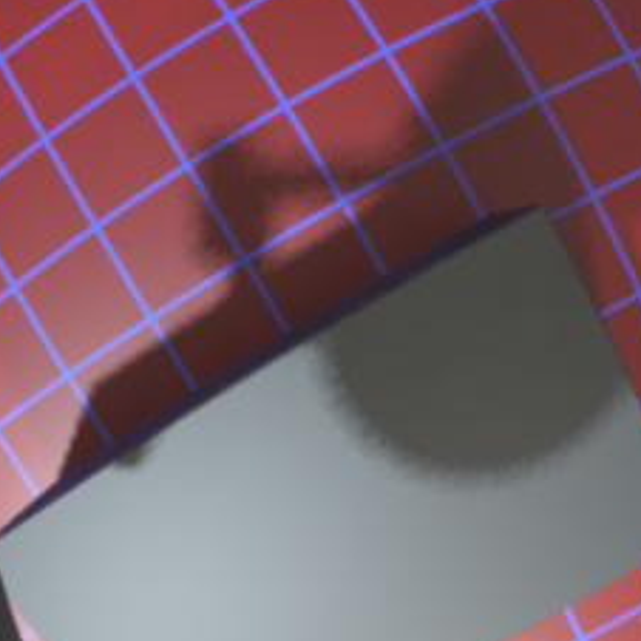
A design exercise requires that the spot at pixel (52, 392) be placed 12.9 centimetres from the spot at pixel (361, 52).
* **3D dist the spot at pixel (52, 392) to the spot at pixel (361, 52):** 13.1 centimetres
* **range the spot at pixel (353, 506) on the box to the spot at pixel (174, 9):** 14.4 centimetres
